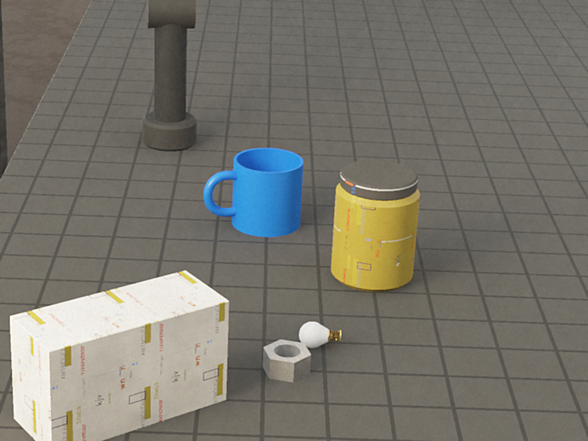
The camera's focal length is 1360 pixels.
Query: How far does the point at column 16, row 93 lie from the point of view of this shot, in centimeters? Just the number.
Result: 430.2
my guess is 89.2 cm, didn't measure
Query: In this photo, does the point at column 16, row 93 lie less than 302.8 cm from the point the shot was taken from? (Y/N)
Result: N
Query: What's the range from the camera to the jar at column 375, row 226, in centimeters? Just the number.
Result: 135.9
